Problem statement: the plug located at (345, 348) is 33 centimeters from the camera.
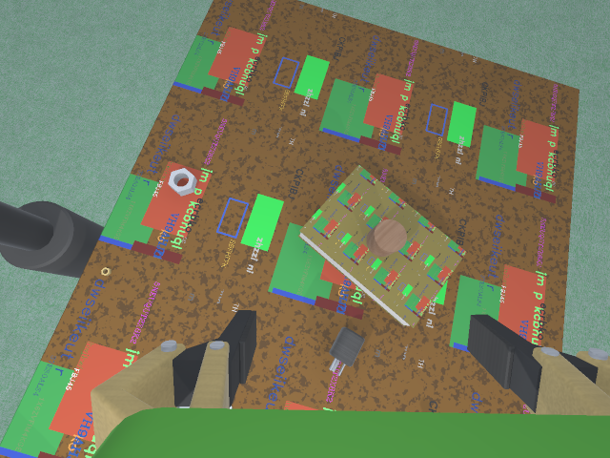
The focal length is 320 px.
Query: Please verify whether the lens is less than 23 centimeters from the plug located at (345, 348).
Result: No
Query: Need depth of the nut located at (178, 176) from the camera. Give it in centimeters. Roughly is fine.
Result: 38
